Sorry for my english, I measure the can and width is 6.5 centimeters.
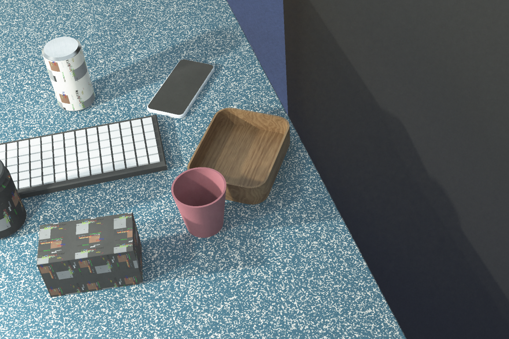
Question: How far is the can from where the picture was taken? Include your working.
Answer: Physical span = 6.5 cm, as given
Edge pixels: (50, 79), (87, 67)
Span in the image = sqrt((87 - 50)^2 + (79 - 67)^2) = 39 px
Focal length ≈ 770 px
Distance from the camera = focal length * physical span / span in the image = 770 * 6.5 / 39 = 128.3 cm
